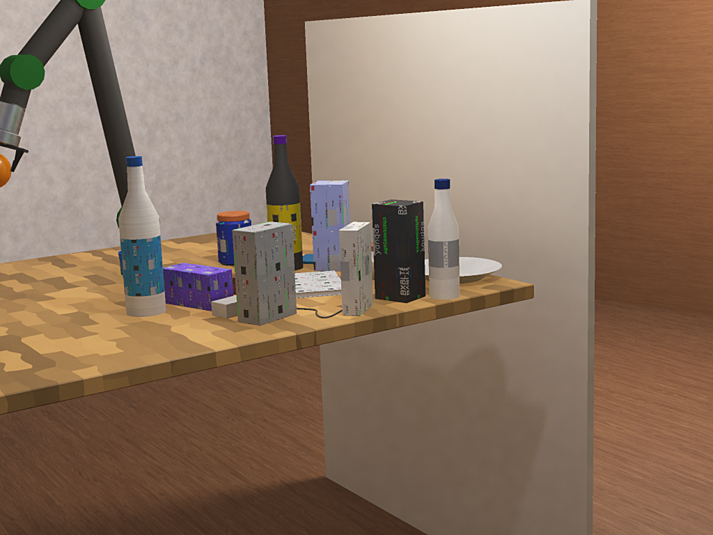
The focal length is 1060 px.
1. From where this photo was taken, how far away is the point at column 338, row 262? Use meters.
2.36 meters.
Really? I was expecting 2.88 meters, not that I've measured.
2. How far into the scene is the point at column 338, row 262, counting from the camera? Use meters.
2.36 meters.
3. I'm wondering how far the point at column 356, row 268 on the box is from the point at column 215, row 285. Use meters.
0.29 meters.
